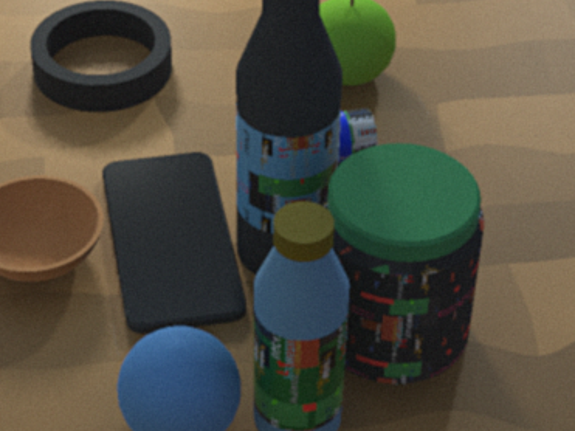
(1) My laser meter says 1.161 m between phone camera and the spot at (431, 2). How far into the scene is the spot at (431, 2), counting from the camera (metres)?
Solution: 1.161 m
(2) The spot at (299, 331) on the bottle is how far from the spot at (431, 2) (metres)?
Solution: Approx. 0.442 m
